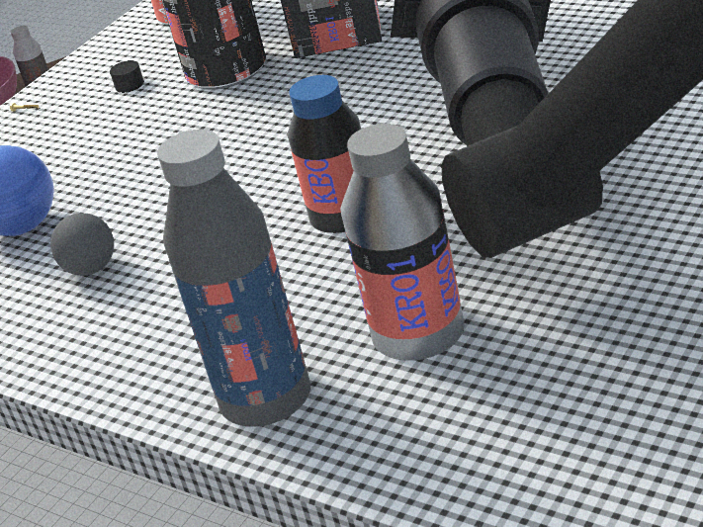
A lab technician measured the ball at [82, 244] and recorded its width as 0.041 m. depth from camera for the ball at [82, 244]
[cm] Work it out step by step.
Physical size ~ 4.1 cm (as stated)
Edges: (60, 266), (104, 222)
Size in pixels = sqrt((104 - 60)**2 + (266 - 222)**2) = 62 px
Focal length ~ 1320 px
Distance from the camera = focal length * physical size / size in pixels = 1320 * 4.1 / 62 = 87.3 cm
